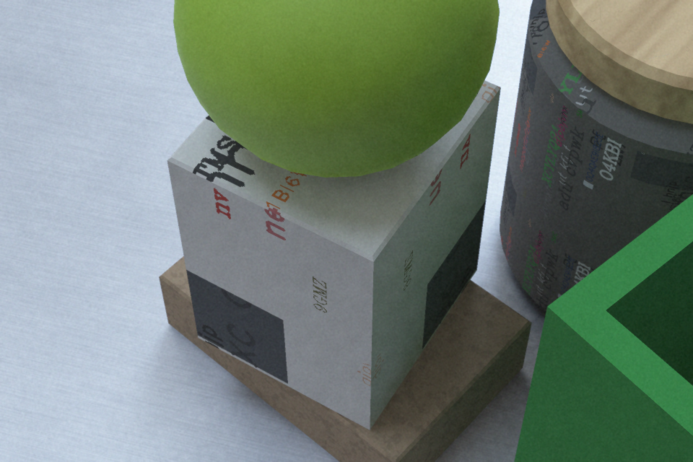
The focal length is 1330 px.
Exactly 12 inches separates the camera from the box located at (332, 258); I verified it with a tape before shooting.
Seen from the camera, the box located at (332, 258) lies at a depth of 12 inches.
